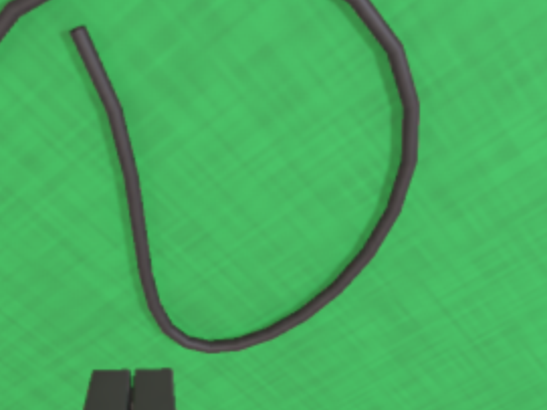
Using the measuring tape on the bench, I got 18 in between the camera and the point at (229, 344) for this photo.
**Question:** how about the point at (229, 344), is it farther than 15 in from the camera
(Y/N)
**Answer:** Y

